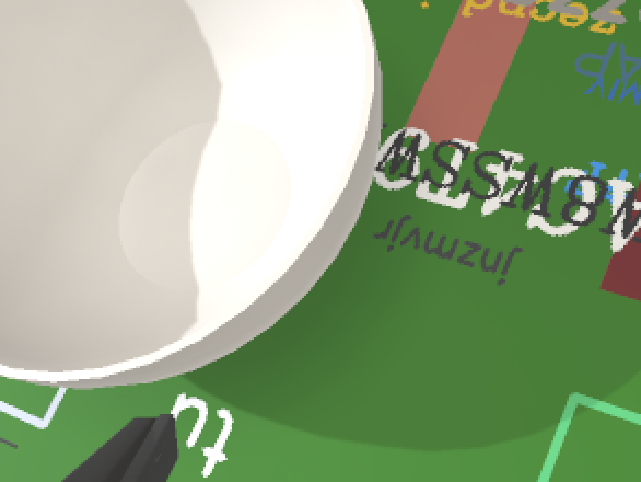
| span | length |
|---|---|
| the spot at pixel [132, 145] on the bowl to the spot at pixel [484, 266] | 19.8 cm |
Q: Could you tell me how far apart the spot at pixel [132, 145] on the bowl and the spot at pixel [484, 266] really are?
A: 19.8 cm
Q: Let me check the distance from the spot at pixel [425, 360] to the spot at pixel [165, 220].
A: 15.4 cm
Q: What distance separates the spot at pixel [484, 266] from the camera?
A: 43.2 cm
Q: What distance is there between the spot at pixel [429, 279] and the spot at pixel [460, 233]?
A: 2.5 cm
